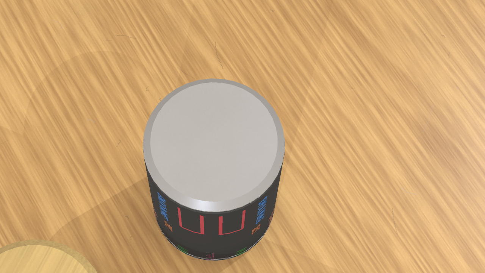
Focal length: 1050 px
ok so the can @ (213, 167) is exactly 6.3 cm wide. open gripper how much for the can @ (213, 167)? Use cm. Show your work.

Actual span: about 6.3 cm (given)
There's nothing to calculate: the width is 6.3 cm.
